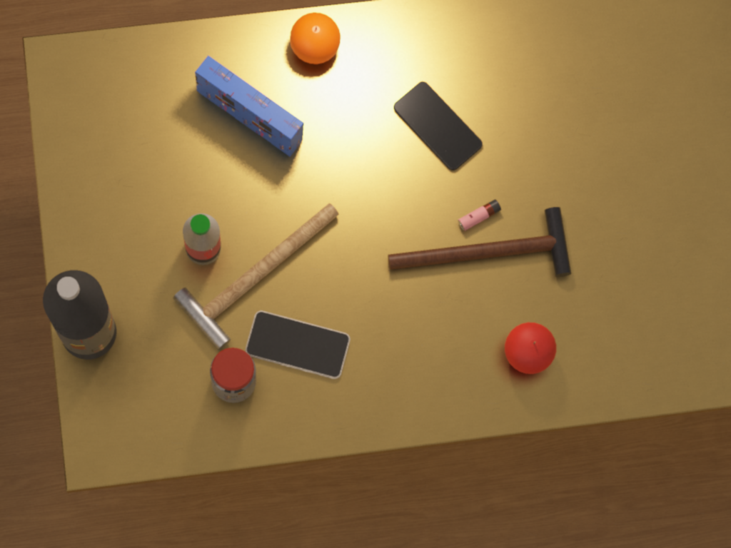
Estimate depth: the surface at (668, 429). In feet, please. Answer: 11.4 ft
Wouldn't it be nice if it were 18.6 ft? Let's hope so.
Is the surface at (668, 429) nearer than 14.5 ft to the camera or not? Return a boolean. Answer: true
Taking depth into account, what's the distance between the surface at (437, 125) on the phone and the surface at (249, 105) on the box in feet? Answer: 1 ft
